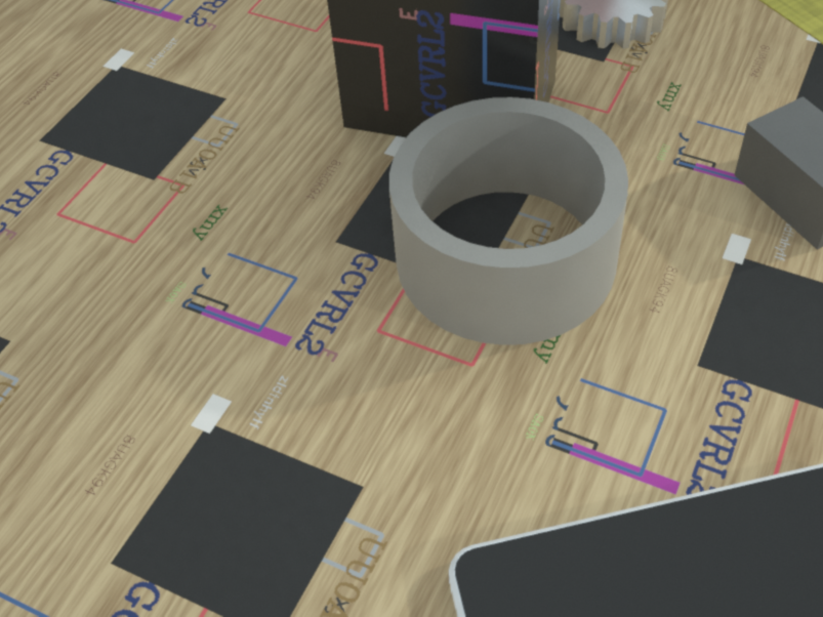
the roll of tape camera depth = 18.5 inches
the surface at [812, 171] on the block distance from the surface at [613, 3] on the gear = 6.1 inches
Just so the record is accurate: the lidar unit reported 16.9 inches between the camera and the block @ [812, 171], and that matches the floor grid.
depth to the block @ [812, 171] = 16.9 inches
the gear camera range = 20.9 inches
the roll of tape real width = 3.3 inches
